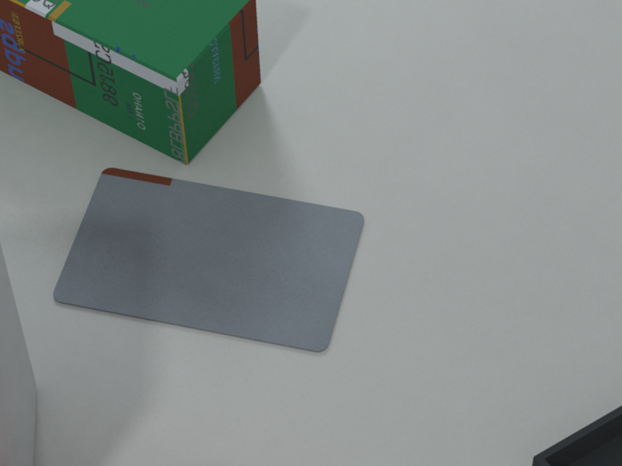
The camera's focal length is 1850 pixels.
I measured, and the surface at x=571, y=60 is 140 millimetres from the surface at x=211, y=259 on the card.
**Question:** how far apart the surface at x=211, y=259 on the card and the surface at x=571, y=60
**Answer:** 140 millimetres

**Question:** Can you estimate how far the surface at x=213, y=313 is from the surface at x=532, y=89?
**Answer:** around 133 millimetres

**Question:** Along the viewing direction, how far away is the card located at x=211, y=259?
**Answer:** around 555 millimetres

